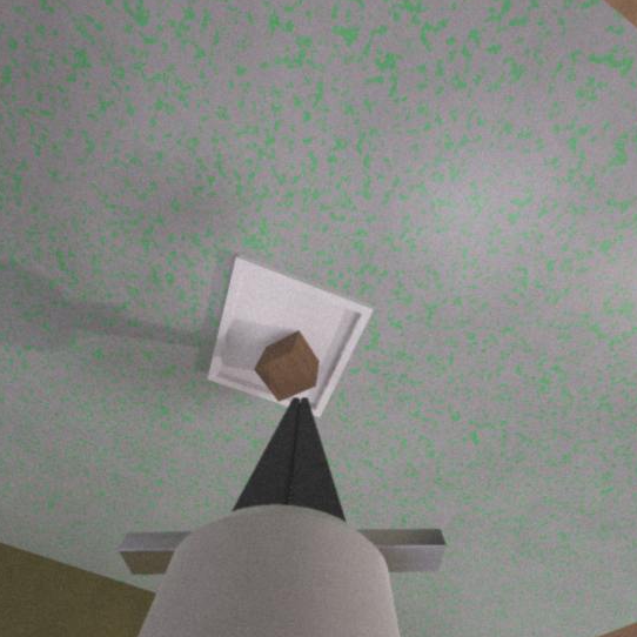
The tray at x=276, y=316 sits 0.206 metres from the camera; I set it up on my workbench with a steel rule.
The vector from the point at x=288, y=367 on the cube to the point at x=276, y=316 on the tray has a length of 0.044 metres.
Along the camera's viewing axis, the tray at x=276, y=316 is 0.206 metres out.
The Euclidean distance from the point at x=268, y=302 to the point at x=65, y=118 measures 0.172 metres.
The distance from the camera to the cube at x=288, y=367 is 0.184 metres.
